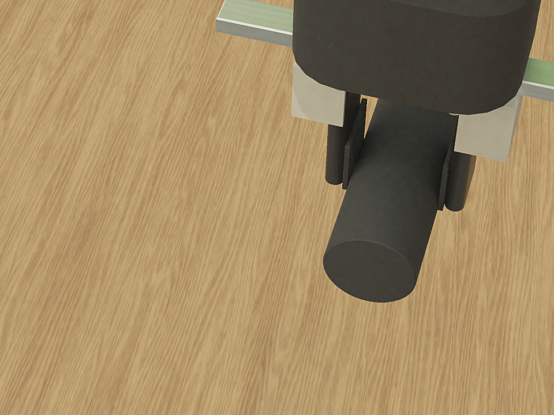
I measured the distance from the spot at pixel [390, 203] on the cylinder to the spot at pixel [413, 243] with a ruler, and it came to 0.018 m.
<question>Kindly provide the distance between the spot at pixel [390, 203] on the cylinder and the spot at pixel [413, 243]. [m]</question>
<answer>0.018</answer>
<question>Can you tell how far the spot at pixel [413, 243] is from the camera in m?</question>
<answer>0.615</answer>
